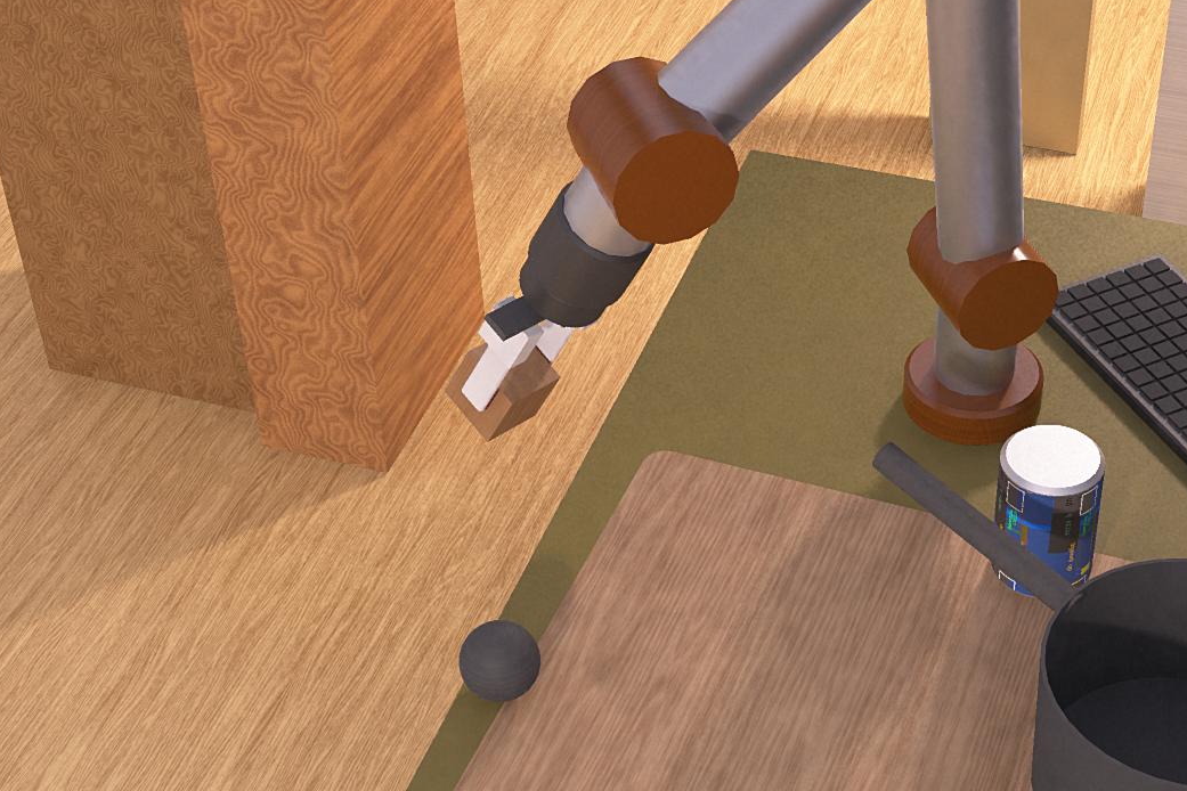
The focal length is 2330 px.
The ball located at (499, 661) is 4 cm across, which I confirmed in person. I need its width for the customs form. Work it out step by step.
Actual size = 4.0 cm (given)
No estimate is needed, so the answer is 4.0 cm.
